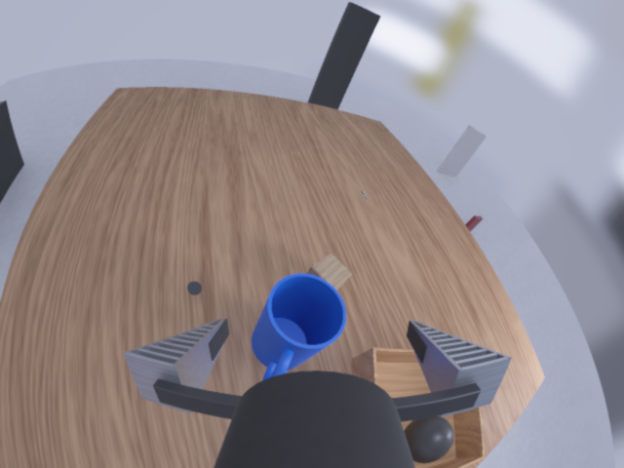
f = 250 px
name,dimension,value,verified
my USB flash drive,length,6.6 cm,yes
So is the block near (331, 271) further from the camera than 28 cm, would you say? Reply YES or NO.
YES
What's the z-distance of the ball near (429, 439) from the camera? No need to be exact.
19 cm
